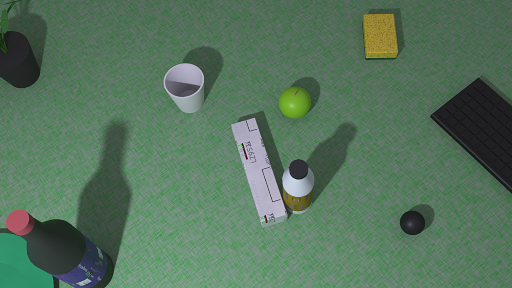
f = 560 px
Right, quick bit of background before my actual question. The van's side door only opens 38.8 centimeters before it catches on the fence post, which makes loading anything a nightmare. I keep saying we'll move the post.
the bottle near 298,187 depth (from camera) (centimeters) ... 90.4
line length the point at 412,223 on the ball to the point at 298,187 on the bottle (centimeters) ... 21.3
